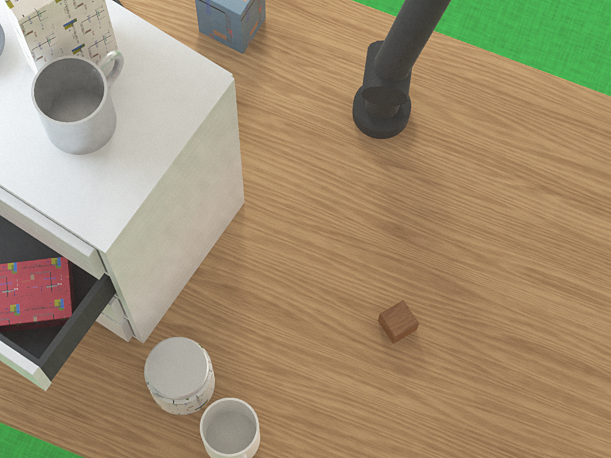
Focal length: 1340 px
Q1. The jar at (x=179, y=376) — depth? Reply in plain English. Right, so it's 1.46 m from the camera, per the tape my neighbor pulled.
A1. 1.46 m from the camera.

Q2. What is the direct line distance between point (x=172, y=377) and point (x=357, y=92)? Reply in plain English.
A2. I get 0.43 m.

